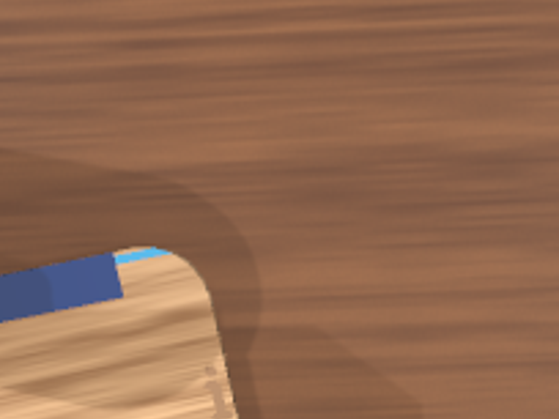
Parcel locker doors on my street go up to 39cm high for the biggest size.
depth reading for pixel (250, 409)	20cm
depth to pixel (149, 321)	20cm
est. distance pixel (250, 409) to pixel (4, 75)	7cm
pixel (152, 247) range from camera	20cm
